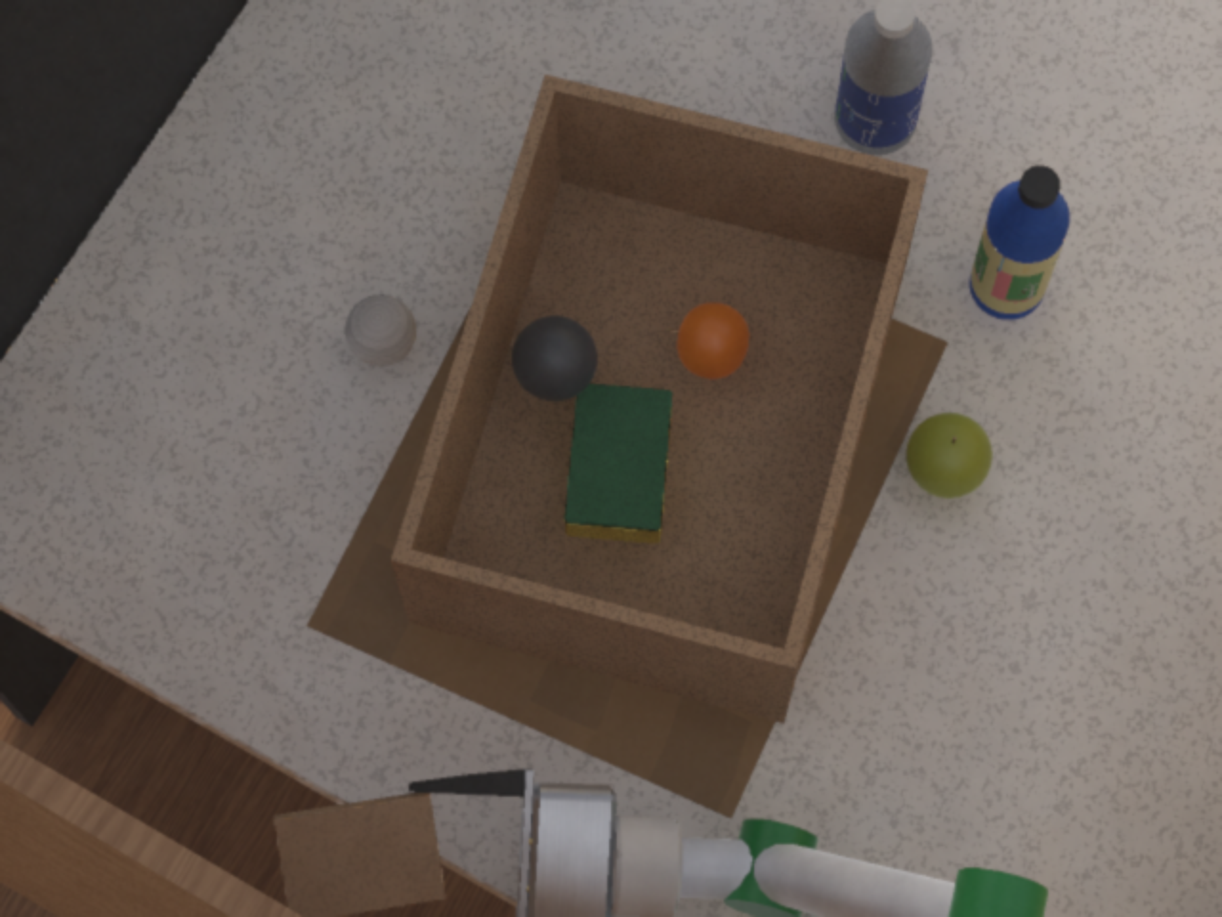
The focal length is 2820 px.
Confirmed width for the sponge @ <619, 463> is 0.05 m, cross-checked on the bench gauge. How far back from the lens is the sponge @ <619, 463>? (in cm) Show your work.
True span ≈ 5.0 cm (given)
Edges: (571, 458), (664, 467)
Span in the image = sqrt((664 - 571)^2 + (467 - 458)^2) = 93 px
Distance = focal length * true span / span in the image = 2820 * 5.0 / 93 = 151.6 cm
